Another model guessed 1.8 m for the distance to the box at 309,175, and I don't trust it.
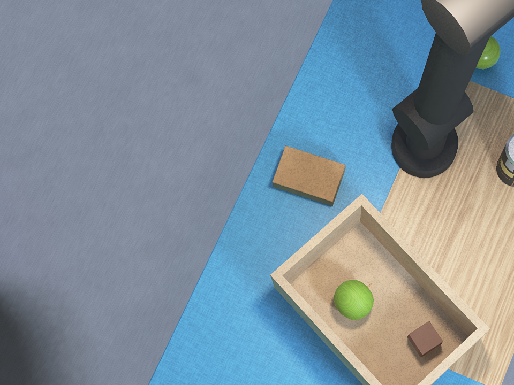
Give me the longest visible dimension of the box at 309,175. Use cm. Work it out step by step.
Depth ≈ 193.6 cm
Endpoints: (278, 165), (339, 185)
Apparent size = √((339 - 278)² + (185 - 165)²) = 64 px
Focal length ≈ 1120 px
Real size = depth × apparent size / focal length = 193.6 × 64 / 1120 = 11.1 cm
